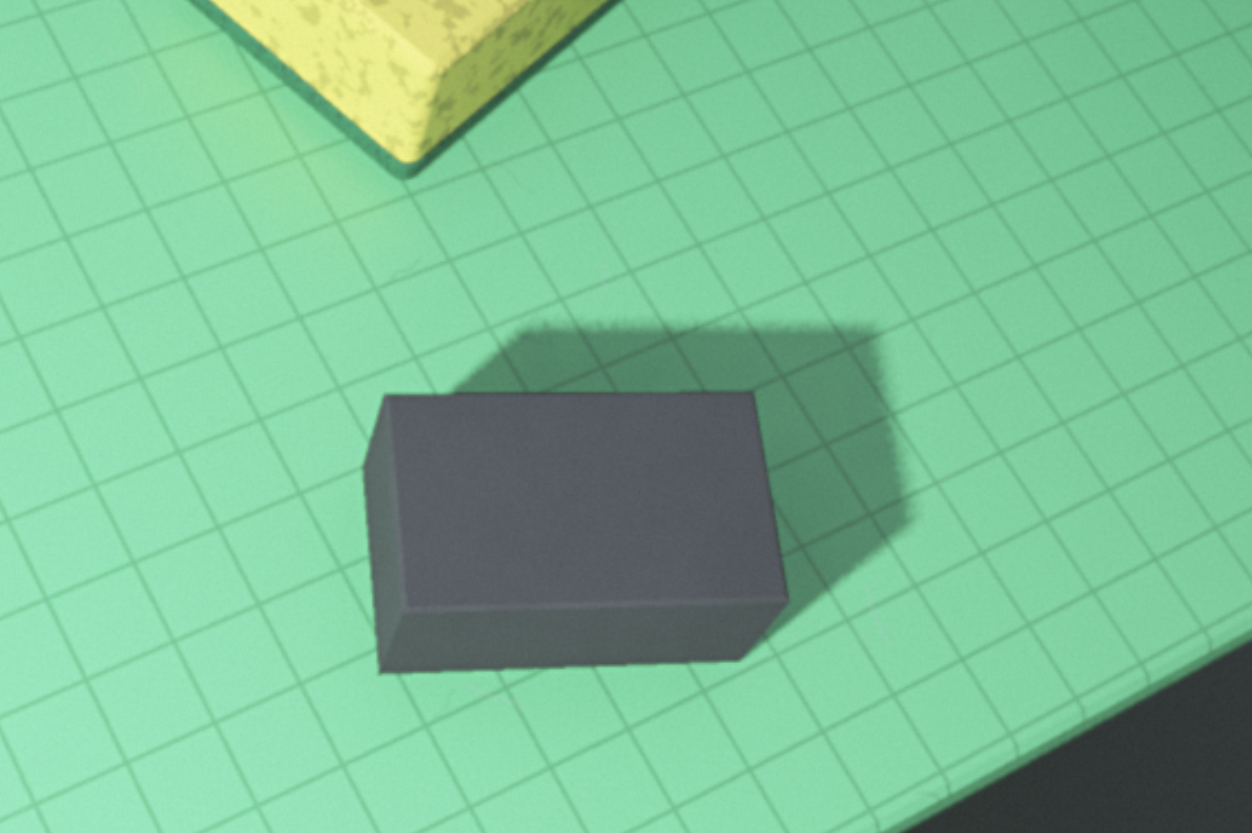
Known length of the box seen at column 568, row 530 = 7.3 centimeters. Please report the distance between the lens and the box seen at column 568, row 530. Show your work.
Real size ≈ 7.3 cm, as given
Edge pixels: (368, 534), (774, 520)
Size in the image = √((774 − 368)² + (534 − 520)²) = 406 px
Focal length ≈ 2090 px
Depth = focal length × real size ÷ size in the image = 2090 × 7.3 ÷ 406 = 37.6 cm
